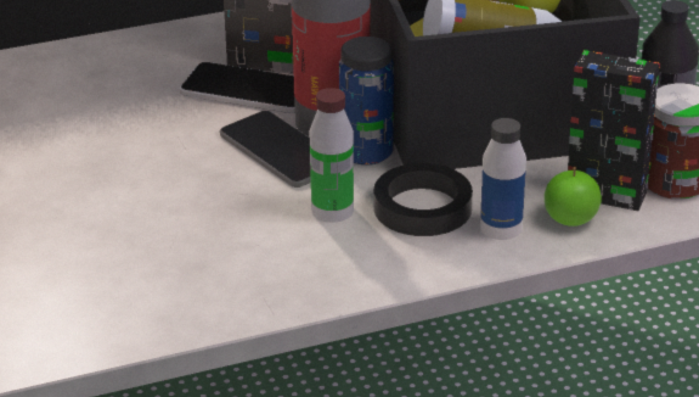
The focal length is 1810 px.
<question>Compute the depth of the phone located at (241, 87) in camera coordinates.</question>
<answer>218 cm</answer>
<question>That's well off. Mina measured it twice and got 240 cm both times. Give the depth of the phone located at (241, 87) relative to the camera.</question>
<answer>240 cm</answer>
